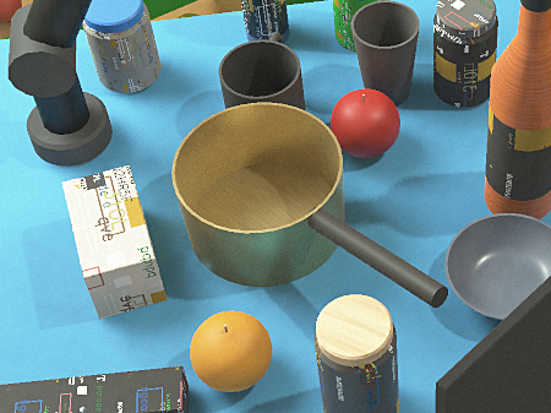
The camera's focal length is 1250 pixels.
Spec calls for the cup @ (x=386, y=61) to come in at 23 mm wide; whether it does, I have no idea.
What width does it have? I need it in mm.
That'd be about 66 mm.
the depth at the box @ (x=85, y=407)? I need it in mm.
Roughly 1141 mm.
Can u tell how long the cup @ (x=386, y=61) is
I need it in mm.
Roughly 98 mm.
